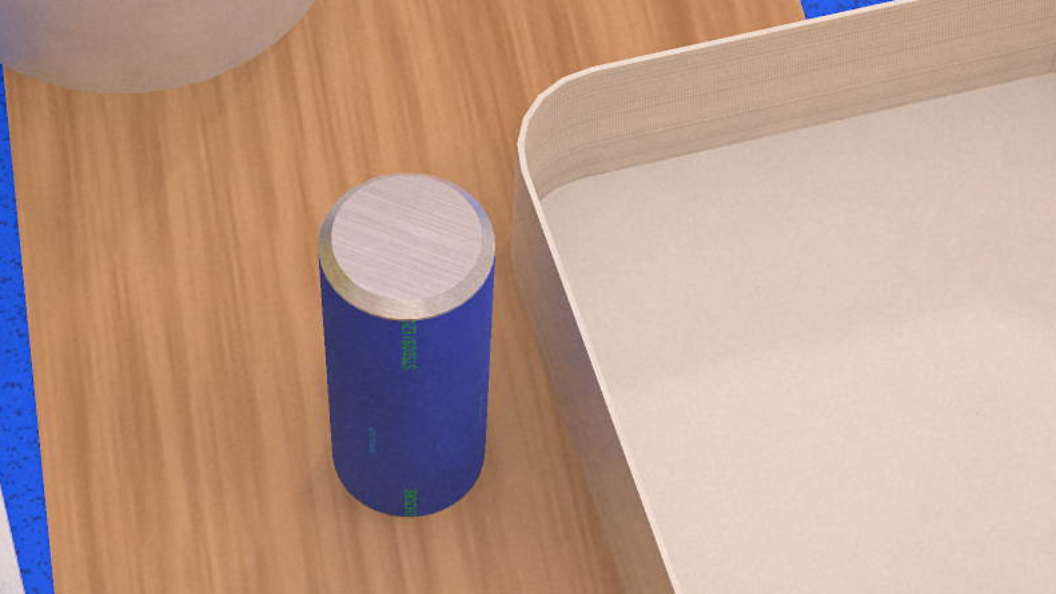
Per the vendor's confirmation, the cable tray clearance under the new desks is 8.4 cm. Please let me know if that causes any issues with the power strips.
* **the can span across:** 5.1 cm
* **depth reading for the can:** 67.9 cm
